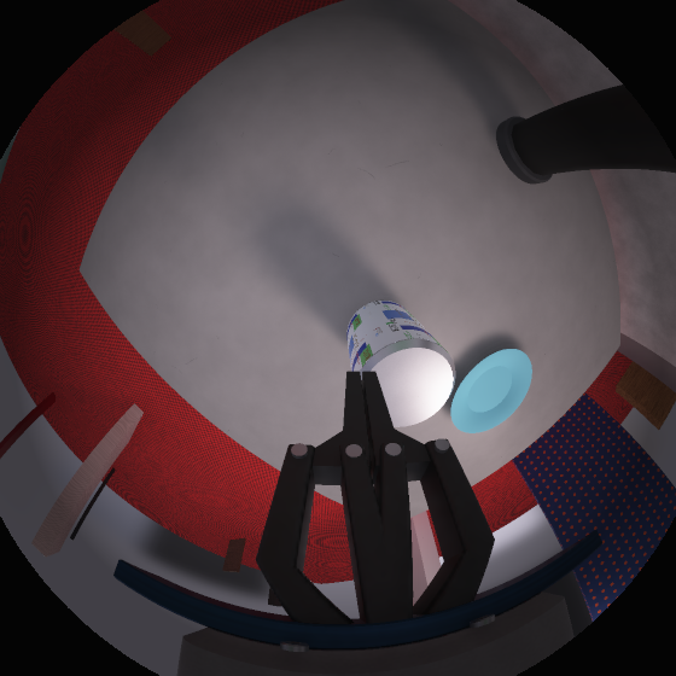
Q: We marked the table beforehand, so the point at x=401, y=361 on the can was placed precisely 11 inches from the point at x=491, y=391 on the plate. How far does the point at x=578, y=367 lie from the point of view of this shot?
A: 13.1 inches
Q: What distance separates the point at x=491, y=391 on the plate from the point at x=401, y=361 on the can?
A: 11 inches
